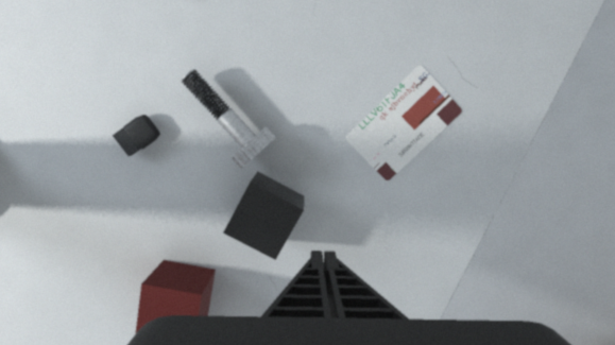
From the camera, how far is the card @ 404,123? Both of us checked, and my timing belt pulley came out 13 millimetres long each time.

325 millimetres

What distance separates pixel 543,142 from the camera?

1209 millimetres

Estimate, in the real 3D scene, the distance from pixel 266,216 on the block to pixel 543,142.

1201 millimetres

